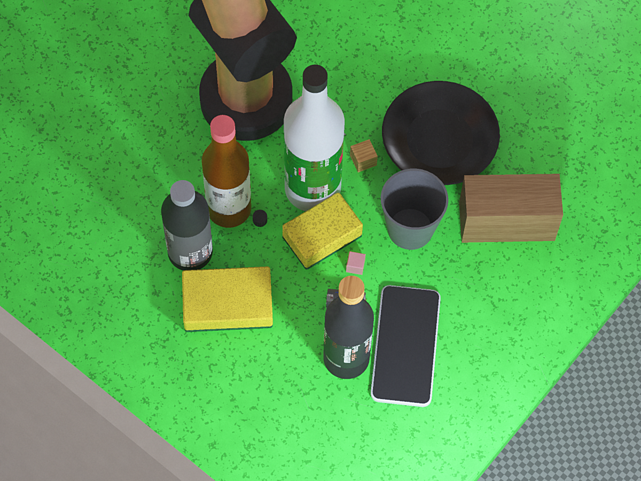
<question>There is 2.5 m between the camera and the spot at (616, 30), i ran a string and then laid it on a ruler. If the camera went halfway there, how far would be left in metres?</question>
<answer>1.25 m</answer>
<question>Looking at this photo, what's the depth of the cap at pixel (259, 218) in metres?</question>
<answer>roughly 2.36 m</answer>
